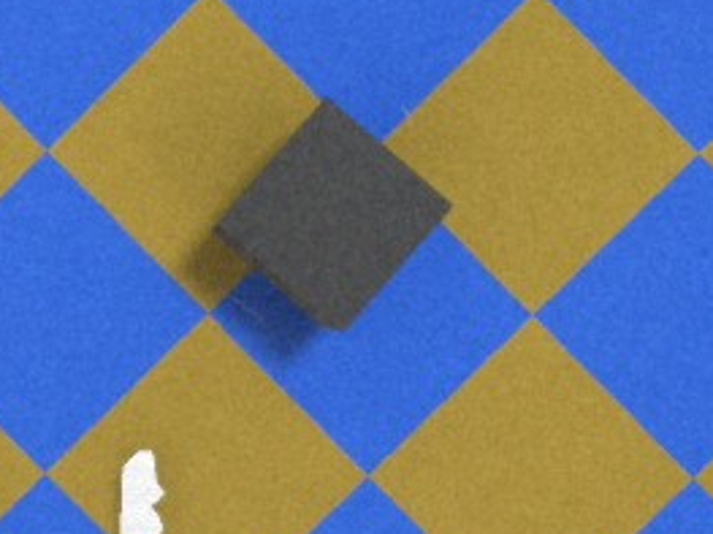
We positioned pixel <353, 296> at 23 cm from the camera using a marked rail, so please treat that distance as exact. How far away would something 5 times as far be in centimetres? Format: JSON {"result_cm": 115}
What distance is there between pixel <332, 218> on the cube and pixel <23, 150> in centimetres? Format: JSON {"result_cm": 7.5}
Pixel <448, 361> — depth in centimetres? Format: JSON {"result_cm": 26.7}
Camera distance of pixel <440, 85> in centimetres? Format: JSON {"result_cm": 26.7}
